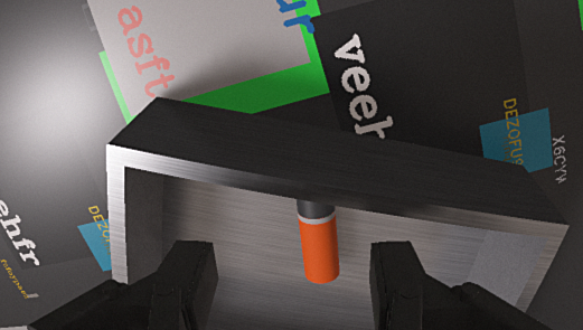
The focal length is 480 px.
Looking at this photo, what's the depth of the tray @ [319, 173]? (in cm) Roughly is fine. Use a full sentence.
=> The range from the camera to the tray @ [319, 173] is 14 cm.
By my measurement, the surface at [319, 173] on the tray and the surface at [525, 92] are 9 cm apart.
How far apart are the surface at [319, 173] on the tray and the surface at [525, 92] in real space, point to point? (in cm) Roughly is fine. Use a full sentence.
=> Measured in 3D, the distance from the surface at [319, 173] on the tray to the surface at [525, 92] is 9 cm.
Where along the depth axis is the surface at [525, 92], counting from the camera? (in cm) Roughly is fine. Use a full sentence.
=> The surface at [525, 92] is at a depth of 17 cm.
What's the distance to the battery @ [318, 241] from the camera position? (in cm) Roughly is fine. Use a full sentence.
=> The camera depth at the battery @ [318, 241] is 18 cm.
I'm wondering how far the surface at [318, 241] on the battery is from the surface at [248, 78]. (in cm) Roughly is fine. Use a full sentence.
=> A string stretched from the surface at [318, 241] on the battery to the surface at [248, 78] would measure 7 cm.
